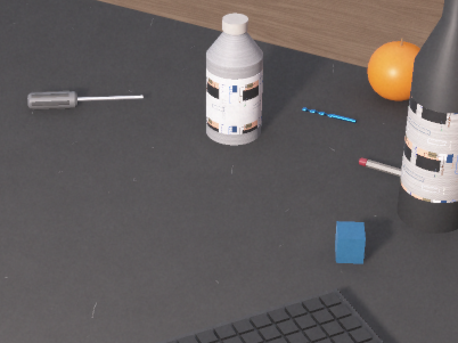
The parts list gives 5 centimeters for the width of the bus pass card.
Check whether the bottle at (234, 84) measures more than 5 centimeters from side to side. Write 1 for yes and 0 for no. 1
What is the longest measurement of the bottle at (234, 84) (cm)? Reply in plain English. The true length of the bottle at (234, 84), not its pixel size, is 16 centimeters.
